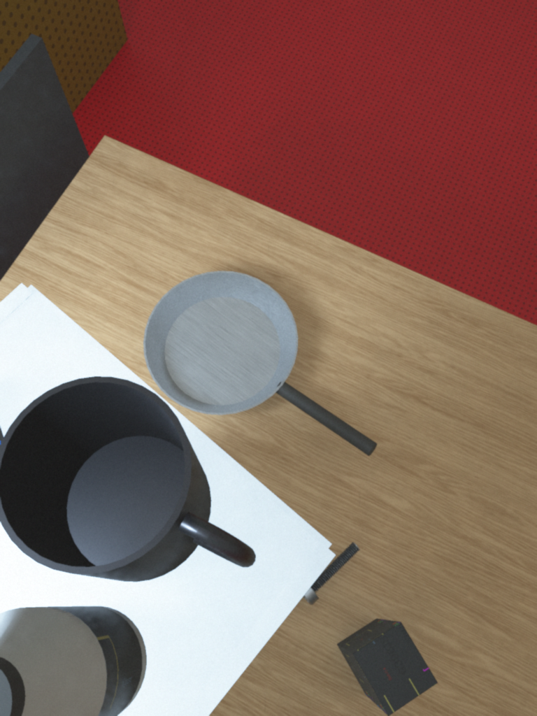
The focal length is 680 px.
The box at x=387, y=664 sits 29.9 in from the camera.
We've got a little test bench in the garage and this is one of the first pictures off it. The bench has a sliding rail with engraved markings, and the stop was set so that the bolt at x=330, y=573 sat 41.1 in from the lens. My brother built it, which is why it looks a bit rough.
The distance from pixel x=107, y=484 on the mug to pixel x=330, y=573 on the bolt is 26.5 in.
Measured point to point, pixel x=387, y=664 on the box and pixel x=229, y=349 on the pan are 22.6 in apart.
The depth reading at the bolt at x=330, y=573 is 41.1 in.
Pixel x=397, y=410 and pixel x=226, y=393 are 11.6 in apart.
